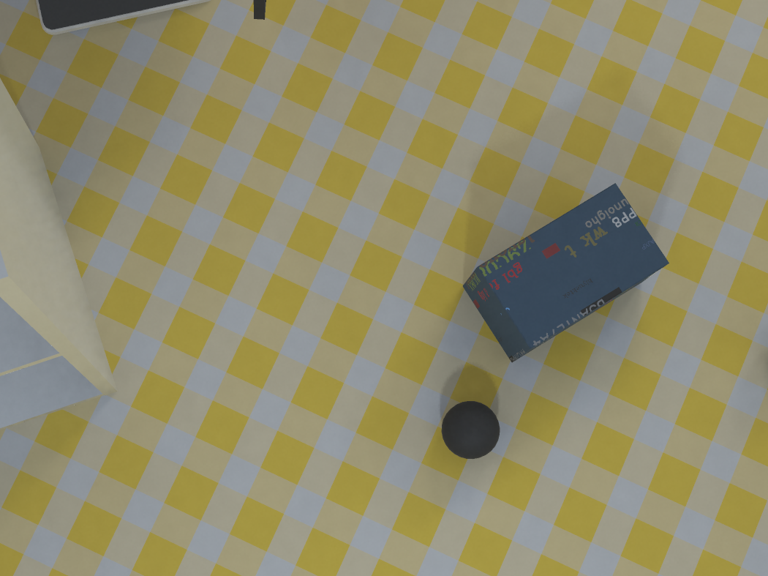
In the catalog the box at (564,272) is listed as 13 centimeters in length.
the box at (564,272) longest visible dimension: 13 centimeters
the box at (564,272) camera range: 96 centimeters
